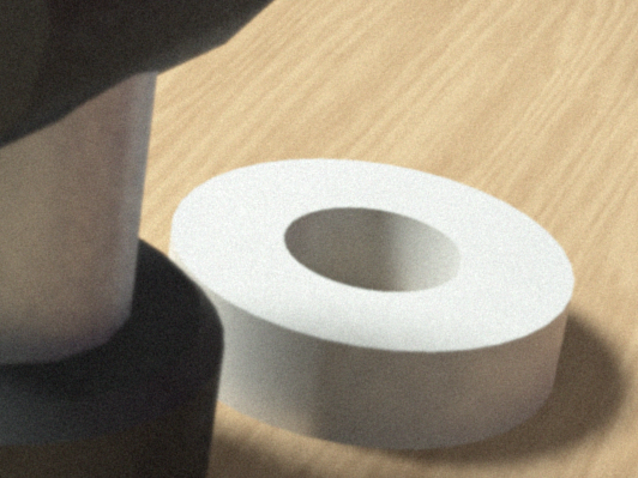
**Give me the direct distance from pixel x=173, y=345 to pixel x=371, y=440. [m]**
0.06

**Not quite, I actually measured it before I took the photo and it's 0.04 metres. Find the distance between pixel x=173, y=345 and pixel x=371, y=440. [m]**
0.04

